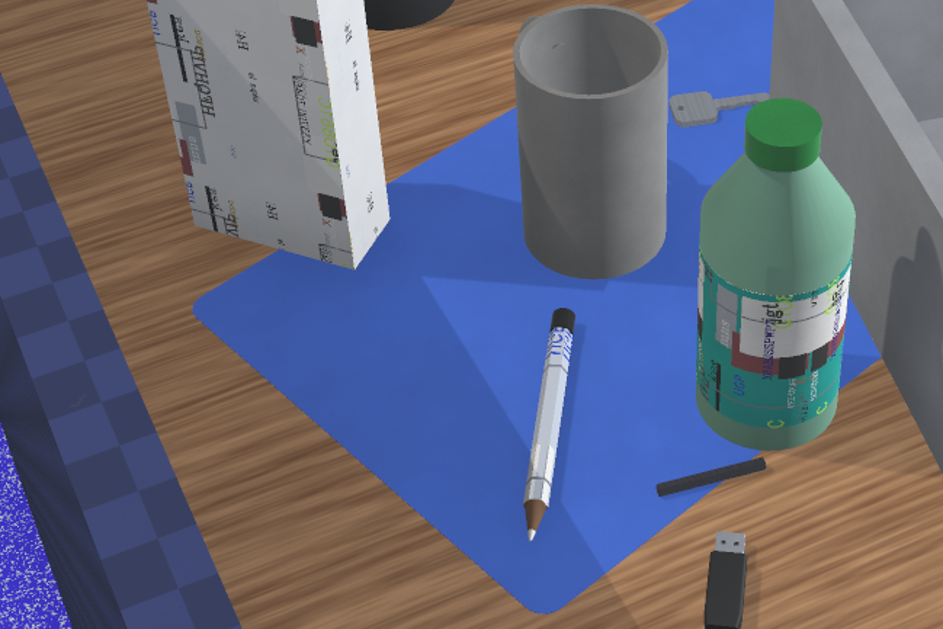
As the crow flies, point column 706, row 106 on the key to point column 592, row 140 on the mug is 161 mm.
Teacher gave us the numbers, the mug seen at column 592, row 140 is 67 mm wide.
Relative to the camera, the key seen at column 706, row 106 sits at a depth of 1007 mm.
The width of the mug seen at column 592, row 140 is 67 mm.
